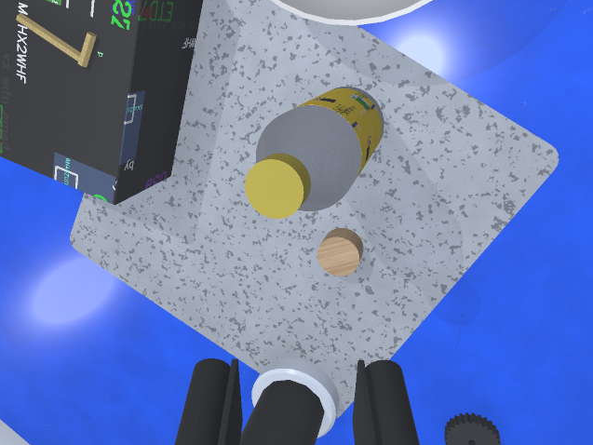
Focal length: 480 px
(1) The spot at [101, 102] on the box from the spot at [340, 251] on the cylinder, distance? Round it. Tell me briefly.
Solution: Somewhere around 0.22 m.
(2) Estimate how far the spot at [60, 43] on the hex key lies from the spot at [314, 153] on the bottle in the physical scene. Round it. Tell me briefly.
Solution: ~0.21 m
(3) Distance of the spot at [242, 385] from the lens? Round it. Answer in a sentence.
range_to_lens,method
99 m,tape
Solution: About 0.53 m, going by the photo. Is 99 m a typo?
